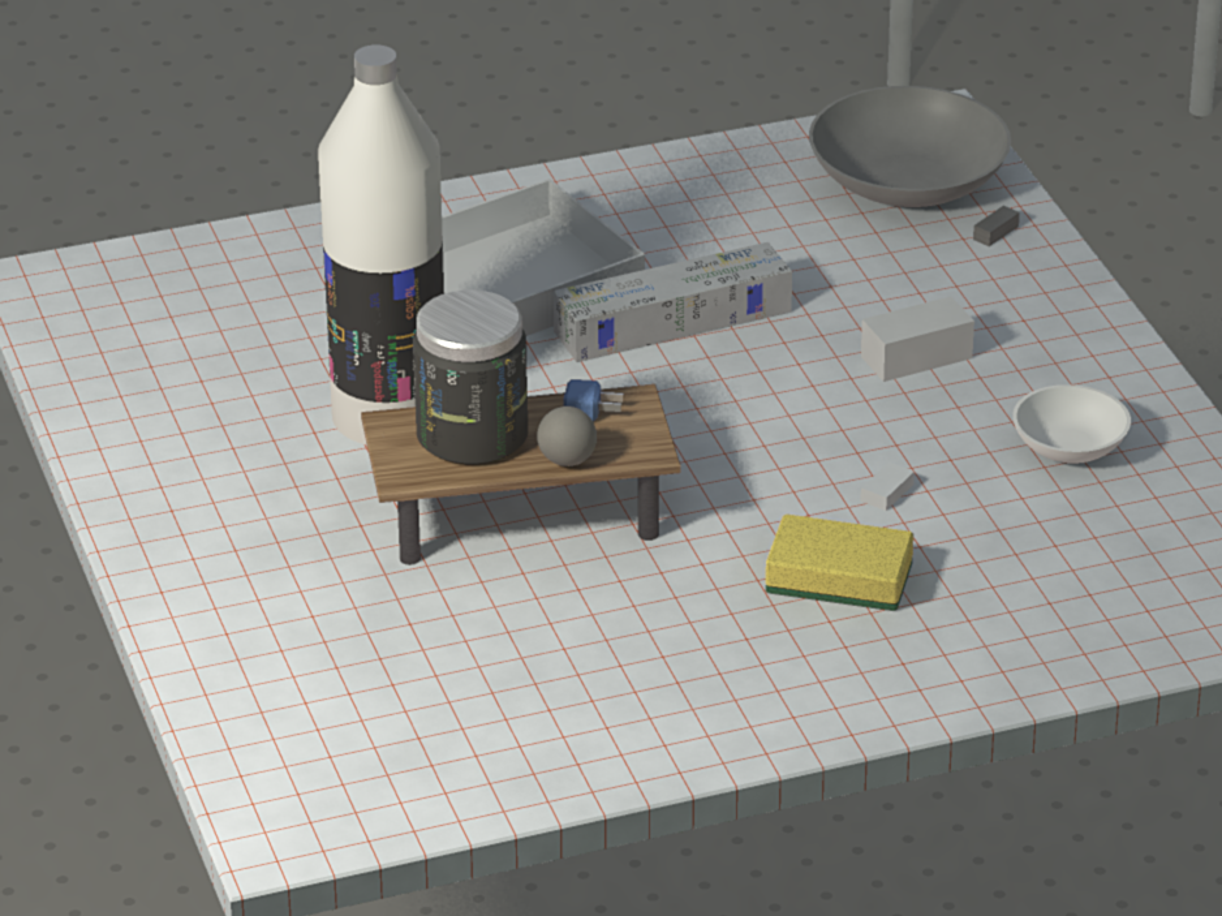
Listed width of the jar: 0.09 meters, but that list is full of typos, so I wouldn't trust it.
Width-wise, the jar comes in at 0.08 meters.
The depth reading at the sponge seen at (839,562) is 3.2 meters.
